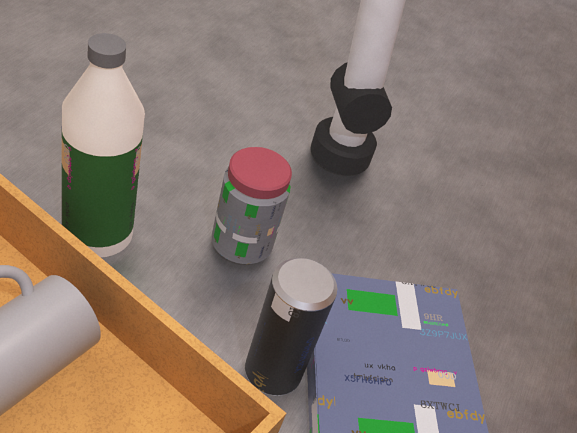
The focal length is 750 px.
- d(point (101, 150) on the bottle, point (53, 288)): 4.8in
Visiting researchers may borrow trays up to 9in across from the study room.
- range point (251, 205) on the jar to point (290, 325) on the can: 5.9in
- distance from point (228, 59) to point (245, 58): 1in
